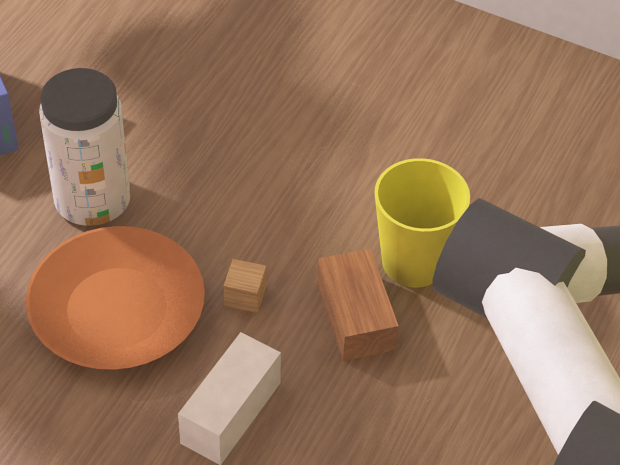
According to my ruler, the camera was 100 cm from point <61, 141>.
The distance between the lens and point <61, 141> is 100 cm.
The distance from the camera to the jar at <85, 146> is 100.1 cm.
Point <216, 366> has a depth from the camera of 95.7 cm.
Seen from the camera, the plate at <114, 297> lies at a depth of 102.8 cm.
